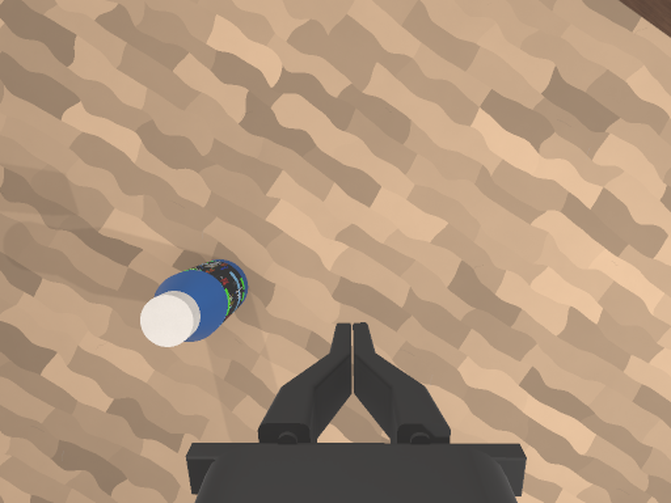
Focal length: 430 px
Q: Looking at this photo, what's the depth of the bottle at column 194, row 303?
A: 25.4 cm
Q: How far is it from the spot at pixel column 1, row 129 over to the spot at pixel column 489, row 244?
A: 41.1 cm
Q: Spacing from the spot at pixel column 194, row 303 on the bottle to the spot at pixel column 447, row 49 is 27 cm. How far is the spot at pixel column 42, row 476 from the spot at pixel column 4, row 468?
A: 3.2 cm
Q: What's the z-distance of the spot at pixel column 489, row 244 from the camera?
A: 35.4 cm
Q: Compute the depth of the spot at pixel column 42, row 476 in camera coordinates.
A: 36.7 cm
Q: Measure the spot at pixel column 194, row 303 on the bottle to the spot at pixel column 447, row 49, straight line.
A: 27 cm
